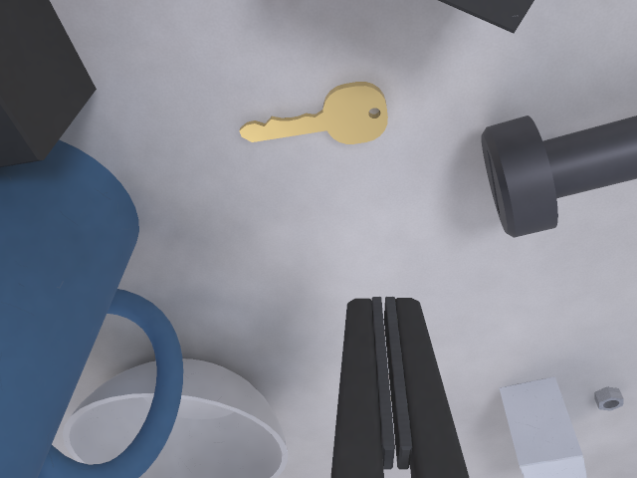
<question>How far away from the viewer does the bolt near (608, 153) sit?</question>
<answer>15.6 cm</answer>
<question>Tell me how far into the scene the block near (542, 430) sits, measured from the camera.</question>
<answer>26.3 cm</answer>
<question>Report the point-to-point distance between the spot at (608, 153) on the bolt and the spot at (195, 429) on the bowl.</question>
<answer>26.3 cm</answer>
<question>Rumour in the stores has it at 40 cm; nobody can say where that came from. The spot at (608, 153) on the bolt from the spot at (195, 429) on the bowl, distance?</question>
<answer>26.3 cm</answer>
